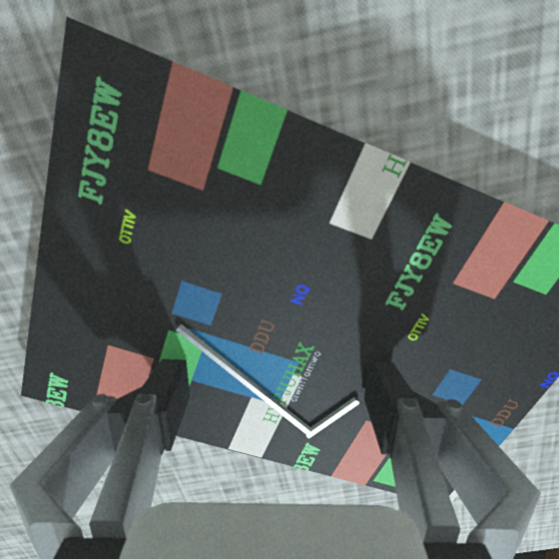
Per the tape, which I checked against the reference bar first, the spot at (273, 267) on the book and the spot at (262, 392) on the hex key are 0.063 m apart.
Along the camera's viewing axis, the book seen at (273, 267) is 0.148 m out.
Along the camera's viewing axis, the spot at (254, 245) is 0.144 m out.
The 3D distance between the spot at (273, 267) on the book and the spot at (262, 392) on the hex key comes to 0.063 m.
